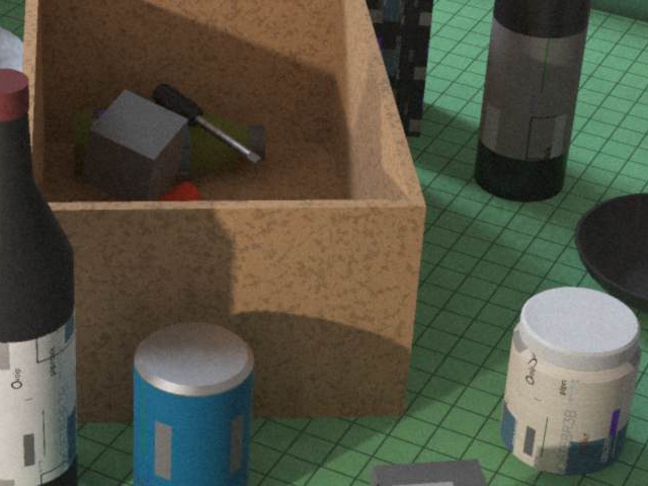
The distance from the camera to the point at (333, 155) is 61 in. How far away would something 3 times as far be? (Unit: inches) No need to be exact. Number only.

183

